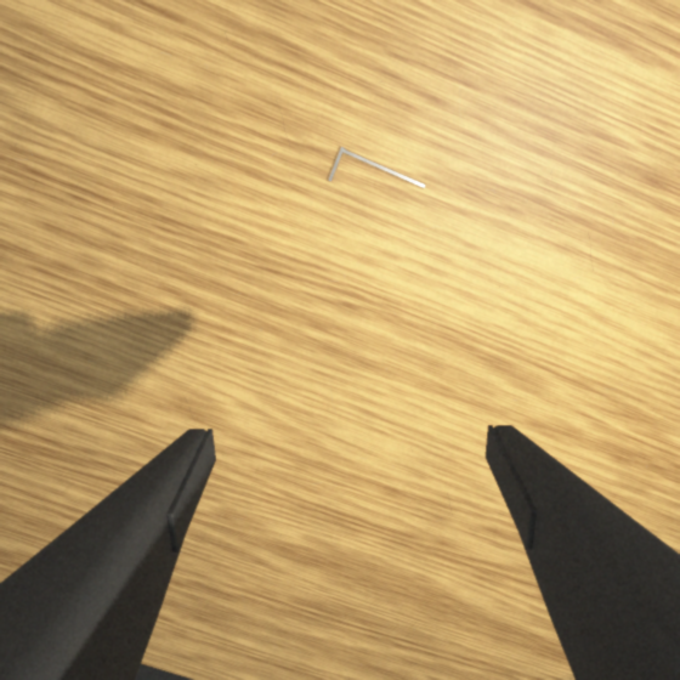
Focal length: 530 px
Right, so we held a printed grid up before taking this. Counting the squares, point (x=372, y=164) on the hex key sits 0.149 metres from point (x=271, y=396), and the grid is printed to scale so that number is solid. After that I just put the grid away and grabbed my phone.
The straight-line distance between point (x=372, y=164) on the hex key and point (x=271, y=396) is 0.149 metres.
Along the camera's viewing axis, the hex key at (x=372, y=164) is 0.274 metres out.
